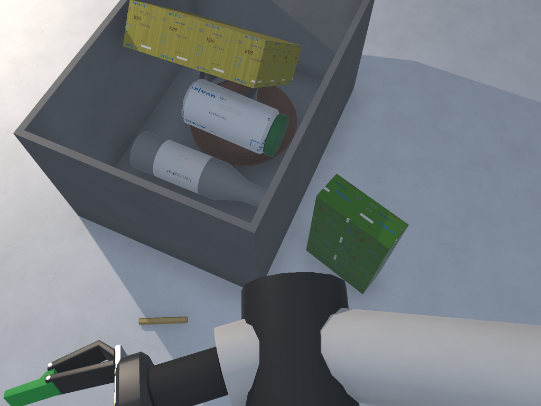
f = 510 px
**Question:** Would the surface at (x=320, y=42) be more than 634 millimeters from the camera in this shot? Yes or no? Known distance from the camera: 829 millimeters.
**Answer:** Yes.

